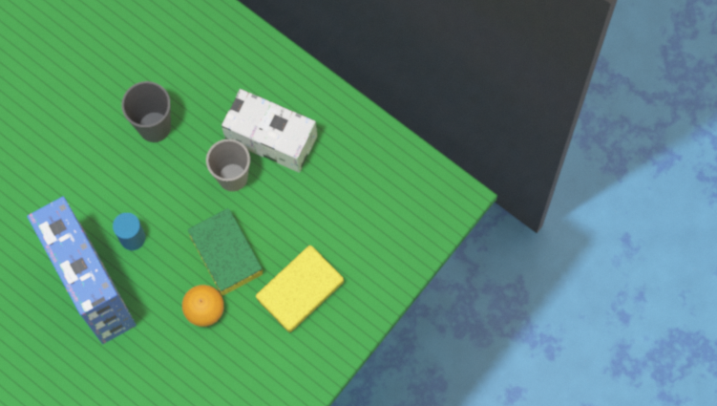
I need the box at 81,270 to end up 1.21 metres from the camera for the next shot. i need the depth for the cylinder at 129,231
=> roughly 2.75 metres
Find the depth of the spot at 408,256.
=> roughly 2.81 metres
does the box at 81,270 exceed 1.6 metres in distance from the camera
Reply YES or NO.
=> YES
